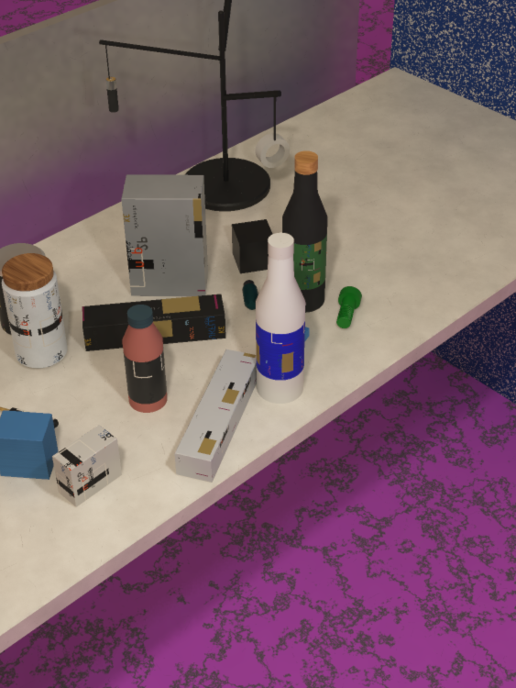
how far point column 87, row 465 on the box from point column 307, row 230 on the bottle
About 0.43 meters

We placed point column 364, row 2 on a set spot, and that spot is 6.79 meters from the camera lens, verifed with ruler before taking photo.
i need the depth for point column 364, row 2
6.79 meters

